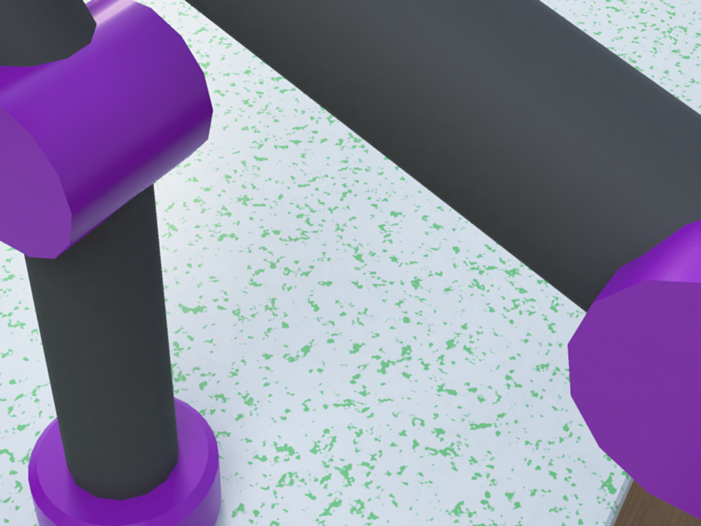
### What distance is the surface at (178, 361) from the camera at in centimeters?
roughly 54.7 centimeters

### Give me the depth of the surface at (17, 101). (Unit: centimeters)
roughly 31.5 centimeters

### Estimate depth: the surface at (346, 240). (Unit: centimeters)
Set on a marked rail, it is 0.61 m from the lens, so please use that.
61 centimeters

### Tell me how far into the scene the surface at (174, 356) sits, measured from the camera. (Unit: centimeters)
roughly 54.6 centimeters

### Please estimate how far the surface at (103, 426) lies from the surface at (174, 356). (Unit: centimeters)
roughly 13.2 centimeters

